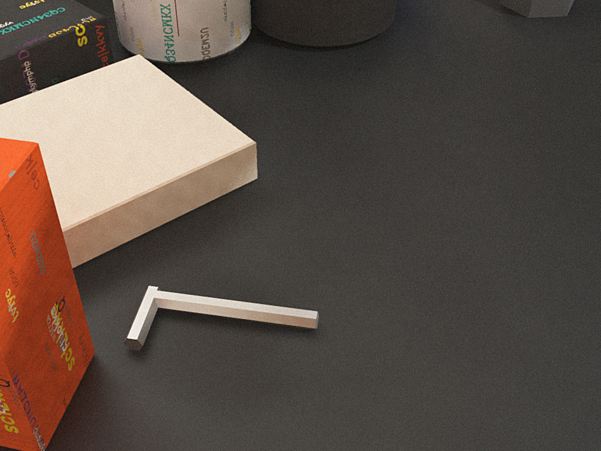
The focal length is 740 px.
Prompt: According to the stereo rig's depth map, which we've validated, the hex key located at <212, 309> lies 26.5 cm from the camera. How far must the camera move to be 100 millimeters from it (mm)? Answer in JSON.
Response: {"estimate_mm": 165}

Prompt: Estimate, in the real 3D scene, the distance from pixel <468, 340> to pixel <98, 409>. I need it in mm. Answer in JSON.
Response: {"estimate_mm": 128}

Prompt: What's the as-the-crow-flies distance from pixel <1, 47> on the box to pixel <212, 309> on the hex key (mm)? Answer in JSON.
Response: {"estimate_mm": 186}

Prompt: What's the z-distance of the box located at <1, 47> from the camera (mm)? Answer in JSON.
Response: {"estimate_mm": 355}

